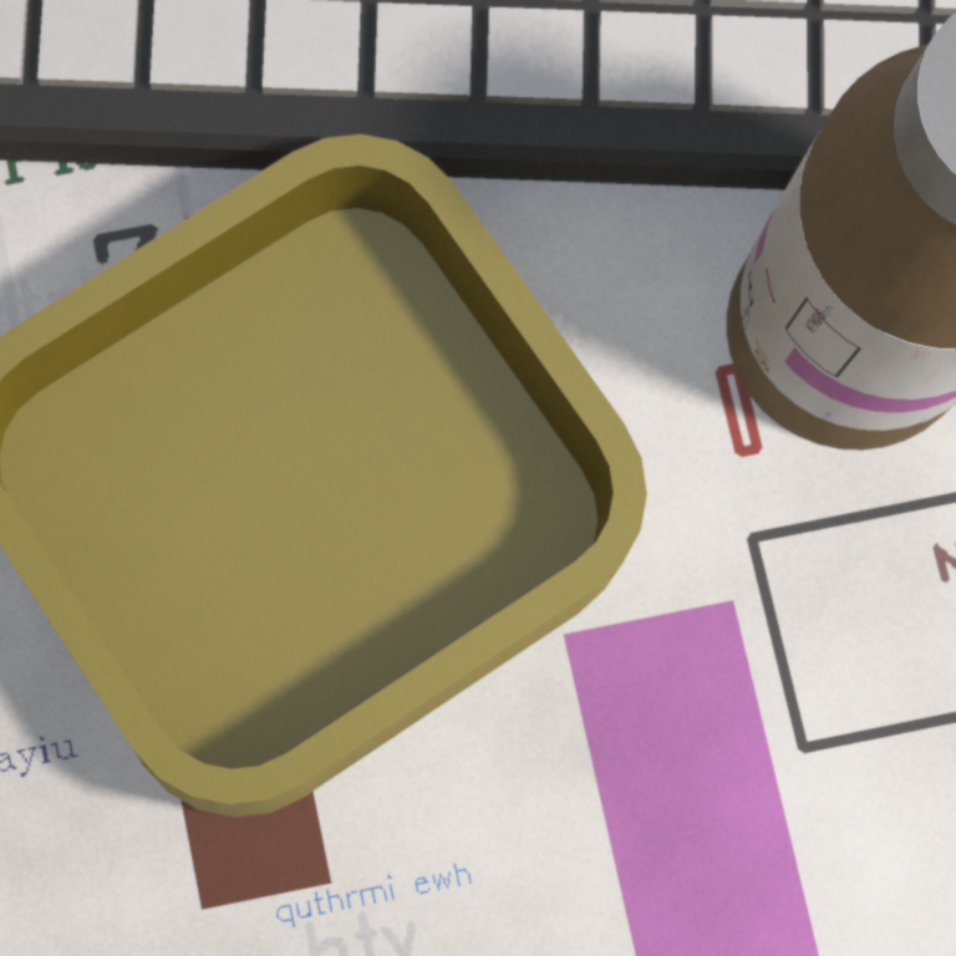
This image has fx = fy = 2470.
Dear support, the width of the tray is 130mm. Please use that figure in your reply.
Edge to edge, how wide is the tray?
130mm
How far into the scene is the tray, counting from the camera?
approx. 577mm
